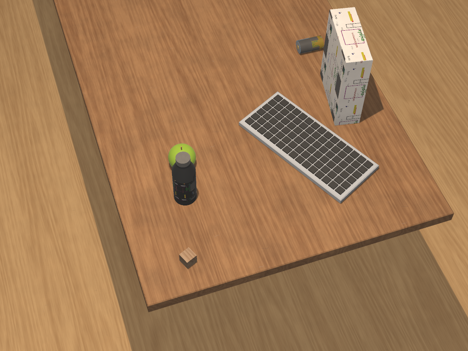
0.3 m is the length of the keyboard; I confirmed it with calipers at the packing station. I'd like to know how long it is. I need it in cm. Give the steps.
Physical size ≈ 30.0 cm (your figure)
There's nothing to calculate: the length is 30.0 cm.
